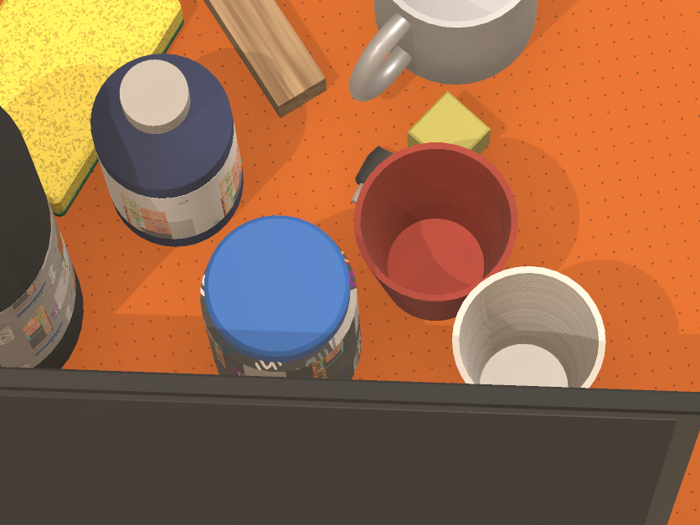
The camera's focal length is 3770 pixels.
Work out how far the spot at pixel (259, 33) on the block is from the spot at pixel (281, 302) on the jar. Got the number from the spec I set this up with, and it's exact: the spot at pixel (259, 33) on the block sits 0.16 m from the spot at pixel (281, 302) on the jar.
0.16 m
